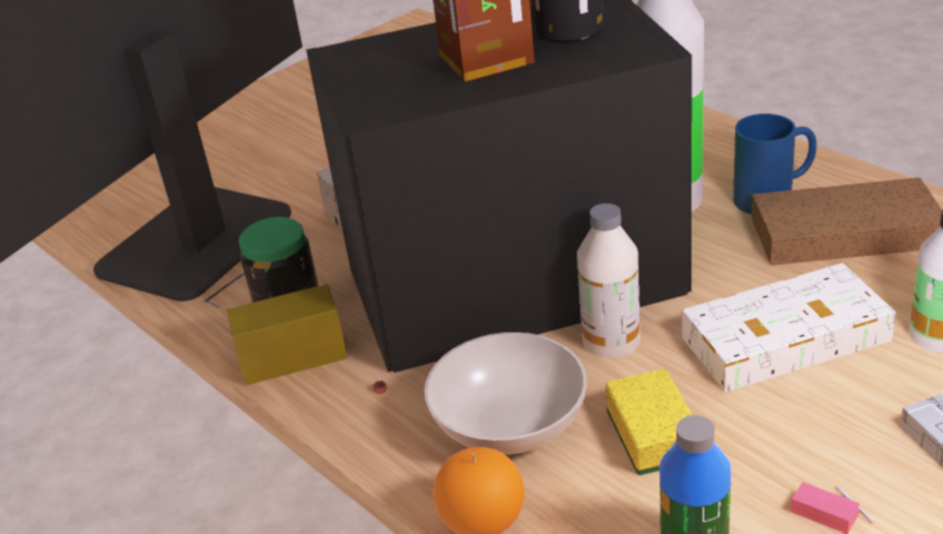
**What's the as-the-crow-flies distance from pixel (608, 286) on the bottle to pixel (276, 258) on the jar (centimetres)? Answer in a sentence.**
The vector from pixel (608, 286) on the bottle to pixel (276, 258) on the jar has a length of 36.8 cm.

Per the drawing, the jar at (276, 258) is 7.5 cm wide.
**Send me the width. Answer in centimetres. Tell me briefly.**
Edge to edge, the jar at (276, 258) spans 7.5 cm.

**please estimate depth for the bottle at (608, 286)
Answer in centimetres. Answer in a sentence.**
The range from the camera to the bottle at (608, 286) is 115.9 cm.

